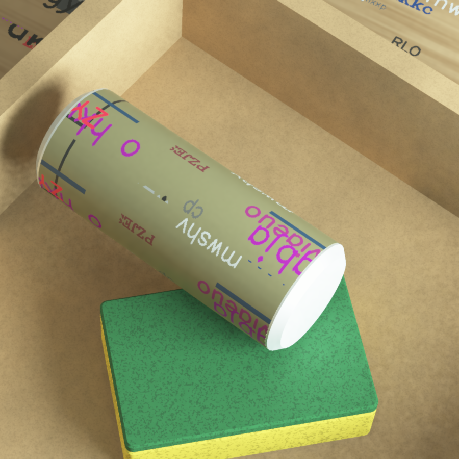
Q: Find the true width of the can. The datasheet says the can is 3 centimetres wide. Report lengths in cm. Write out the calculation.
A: Real size ≈ 3.0 cm (given)
So the width is 3.0 cm.
